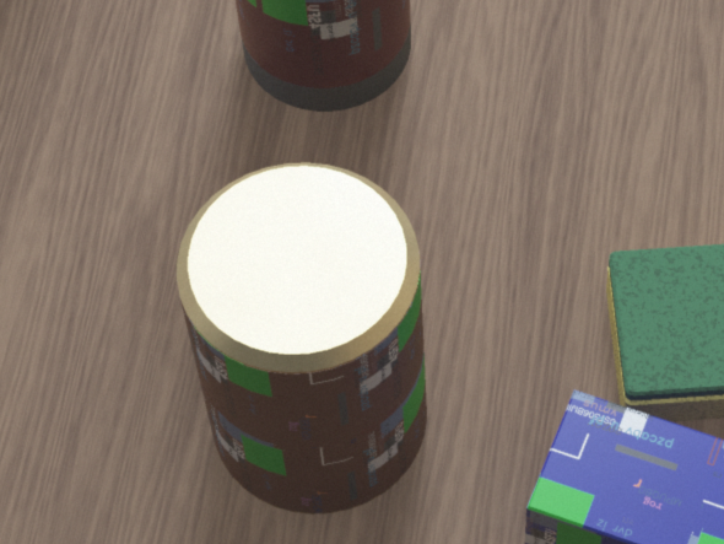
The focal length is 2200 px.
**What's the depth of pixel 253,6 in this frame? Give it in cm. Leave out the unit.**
78.8

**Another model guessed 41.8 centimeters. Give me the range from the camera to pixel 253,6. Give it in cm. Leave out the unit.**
78.8

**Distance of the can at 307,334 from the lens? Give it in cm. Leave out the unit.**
65.3

